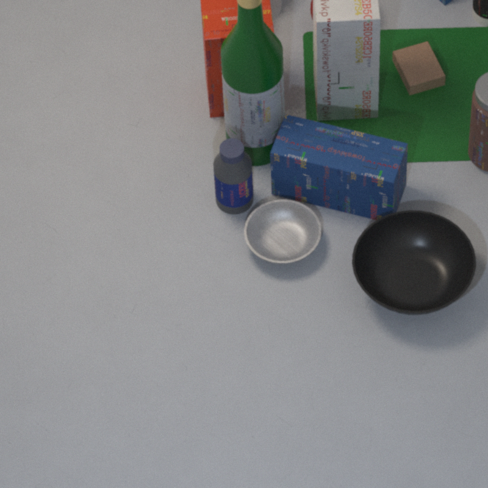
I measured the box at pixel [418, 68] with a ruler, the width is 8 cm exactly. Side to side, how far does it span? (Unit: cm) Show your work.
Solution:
Physical size: about 8.0 cm (from the question)
There's nothing to calculate: the width is 8.0 cm.
